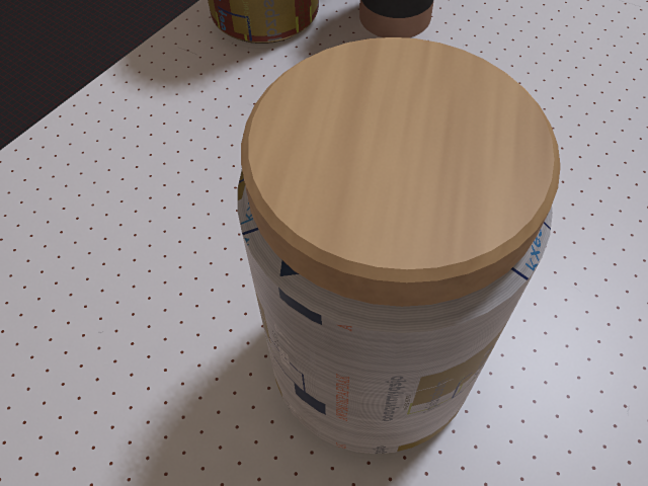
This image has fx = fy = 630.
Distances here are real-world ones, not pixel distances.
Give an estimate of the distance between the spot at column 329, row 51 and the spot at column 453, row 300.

It's about 73 mm.

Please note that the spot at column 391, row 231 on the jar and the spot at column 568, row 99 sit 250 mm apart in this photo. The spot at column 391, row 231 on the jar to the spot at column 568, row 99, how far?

I get 250 mm.

